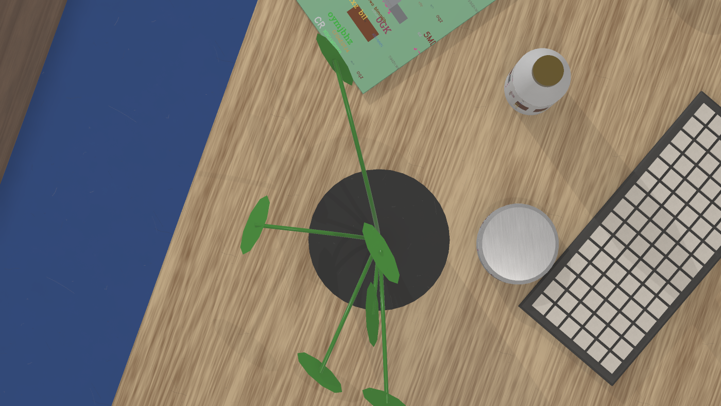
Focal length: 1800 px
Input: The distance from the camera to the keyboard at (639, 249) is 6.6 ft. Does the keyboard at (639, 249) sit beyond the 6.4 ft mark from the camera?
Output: Yes.
